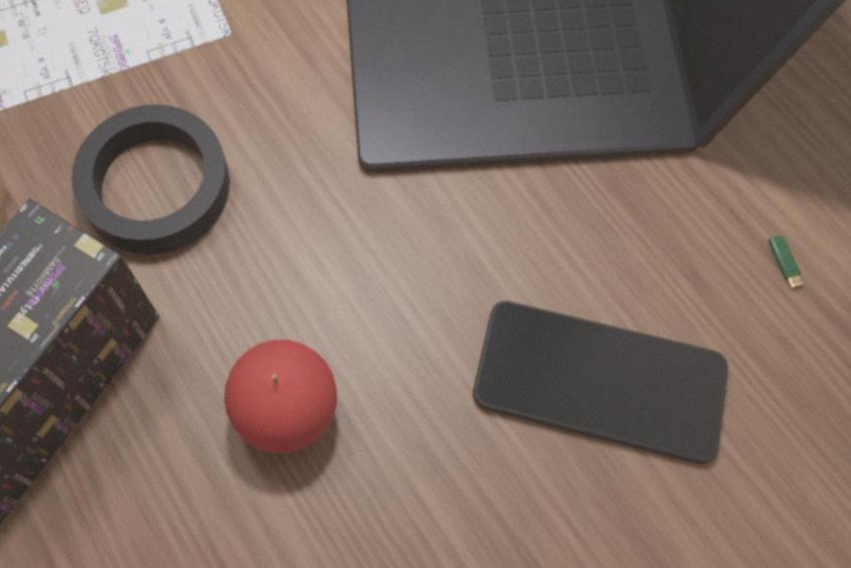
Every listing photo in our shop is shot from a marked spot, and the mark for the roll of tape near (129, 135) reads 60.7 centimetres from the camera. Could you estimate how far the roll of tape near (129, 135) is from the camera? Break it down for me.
Depth = 60.7 cm (from the question)
No estimate is needed, so the answer is 60.7 cm.
